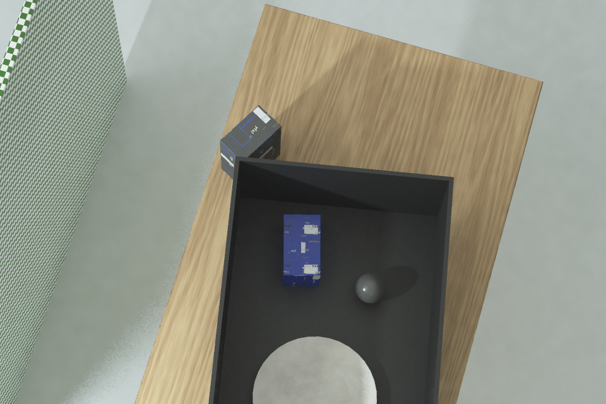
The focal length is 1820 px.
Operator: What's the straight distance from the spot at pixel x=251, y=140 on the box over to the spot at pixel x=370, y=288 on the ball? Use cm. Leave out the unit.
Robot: 36
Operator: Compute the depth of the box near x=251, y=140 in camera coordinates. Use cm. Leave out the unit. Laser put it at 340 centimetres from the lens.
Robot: 340
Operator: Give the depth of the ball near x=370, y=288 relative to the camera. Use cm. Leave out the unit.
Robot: 342
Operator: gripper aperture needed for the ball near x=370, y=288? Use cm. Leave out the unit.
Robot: 5
